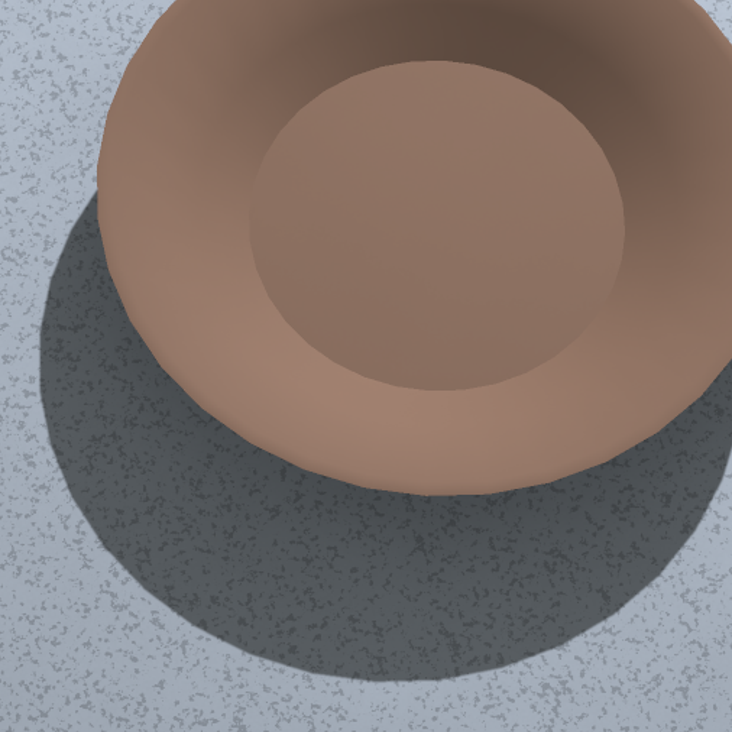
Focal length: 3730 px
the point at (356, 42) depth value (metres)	0.82
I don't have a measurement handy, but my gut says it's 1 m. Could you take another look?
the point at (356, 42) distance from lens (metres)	0.82
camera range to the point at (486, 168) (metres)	0.811
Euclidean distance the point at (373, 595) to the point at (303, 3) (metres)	0.136
